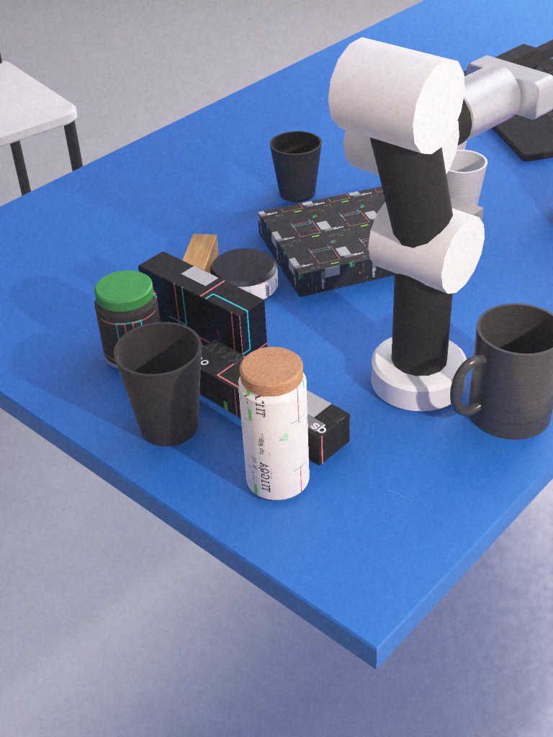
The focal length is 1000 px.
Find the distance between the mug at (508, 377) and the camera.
986mm
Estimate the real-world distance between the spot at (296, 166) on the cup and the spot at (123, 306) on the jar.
418mm
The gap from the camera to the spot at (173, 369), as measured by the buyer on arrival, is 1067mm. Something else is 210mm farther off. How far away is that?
1277mm
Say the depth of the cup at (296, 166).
1392mm
